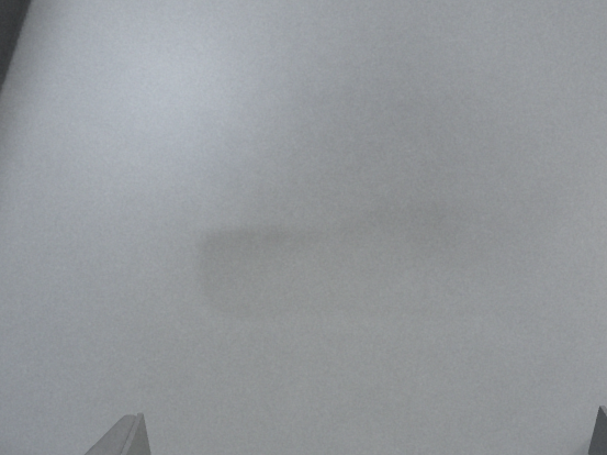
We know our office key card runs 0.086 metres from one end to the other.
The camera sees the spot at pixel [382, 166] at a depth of 0.145 metres.
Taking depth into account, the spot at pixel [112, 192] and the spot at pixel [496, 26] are 0.105 metres apart.
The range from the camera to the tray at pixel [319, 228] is 0.153 metres.
